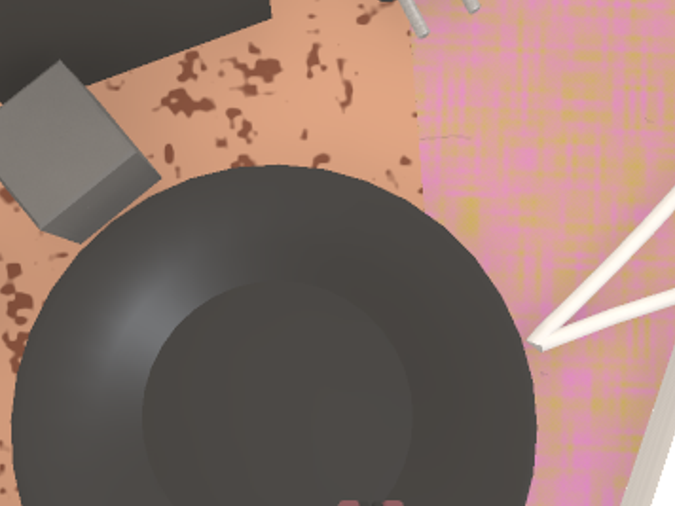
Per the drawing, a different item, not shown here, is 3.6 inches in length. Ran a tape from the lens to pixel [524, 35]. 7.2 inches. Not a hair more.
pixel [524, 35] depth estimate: 7.2 inches.
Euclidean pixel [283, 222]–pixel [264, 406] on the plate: 1.9 inches.
